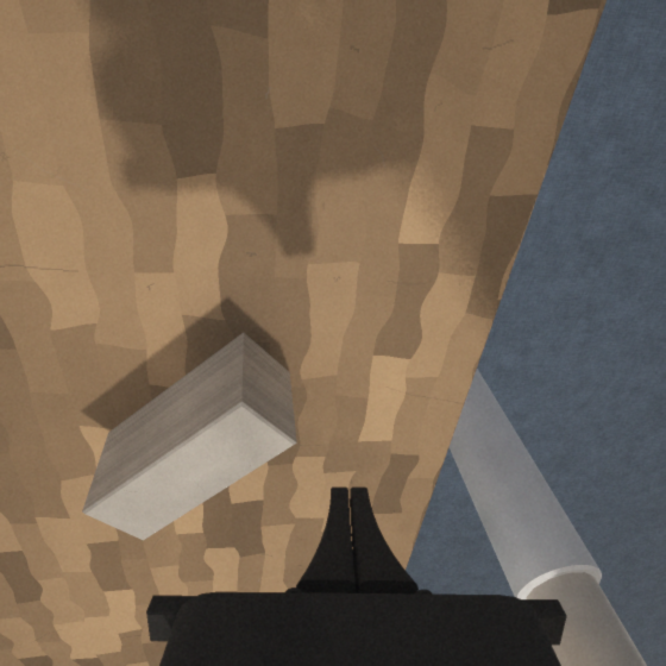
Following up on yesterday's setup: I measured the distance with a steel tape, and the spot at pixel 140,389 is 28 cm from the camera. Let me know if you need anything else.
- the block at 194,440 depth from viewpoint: 22.8 cm
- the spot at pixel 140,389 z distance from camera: 28 cm
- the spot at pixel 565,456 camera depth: 169.7 cm
